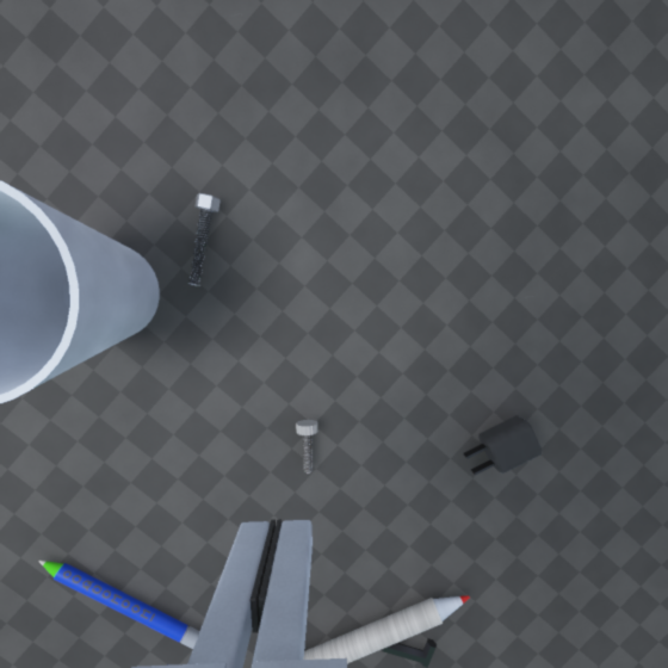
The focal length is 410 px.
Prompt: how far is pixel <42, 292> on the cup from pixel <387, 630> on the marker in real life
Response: 30.9cm

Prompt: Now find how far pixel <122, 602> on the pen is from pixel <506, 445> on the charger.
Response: 27.4cm

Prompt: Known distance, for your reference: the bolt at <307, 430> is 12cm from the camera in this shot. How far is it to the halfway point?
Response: 6cm

